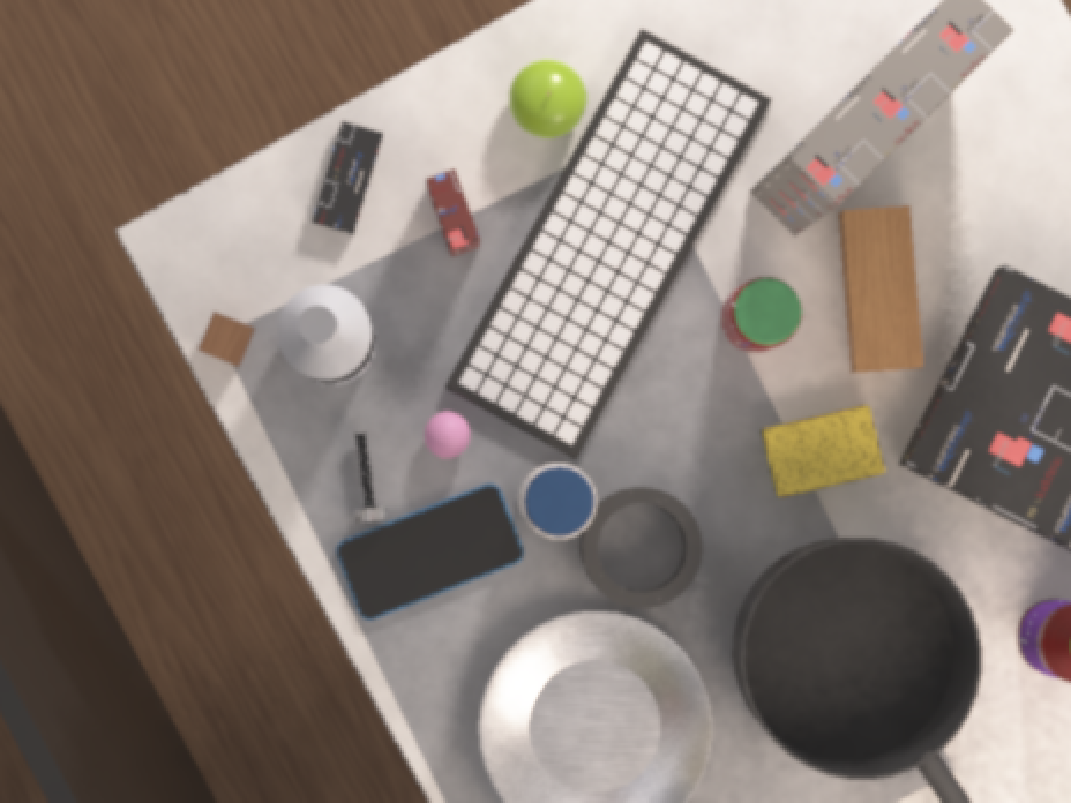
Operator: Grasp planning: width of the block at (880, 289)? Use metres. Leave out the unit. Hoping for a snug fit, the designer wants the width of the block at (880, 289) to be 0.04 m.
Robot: 0.06
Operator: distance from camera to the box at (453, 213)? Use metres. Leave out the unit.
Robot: 2.62
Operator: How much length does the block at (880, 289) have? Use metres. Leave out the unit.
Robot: 0.14
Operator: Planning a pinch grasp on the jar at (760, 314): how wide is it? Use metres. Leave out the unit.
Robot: 0.07
